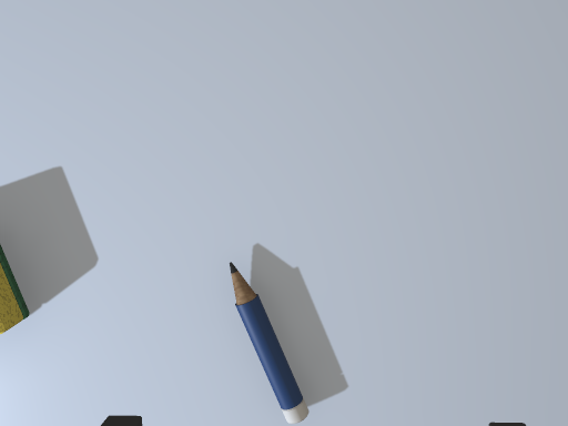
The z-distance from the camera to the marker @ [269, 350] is 30.2 centimetres.
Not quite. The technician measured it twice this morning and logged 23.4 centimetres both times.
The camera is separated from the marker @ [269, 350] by 23.4 centimetres.
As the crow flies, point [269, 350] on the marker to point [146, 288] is 6.4 centimetres.
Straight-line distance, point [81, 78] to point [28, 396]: 15.8 centimetres.
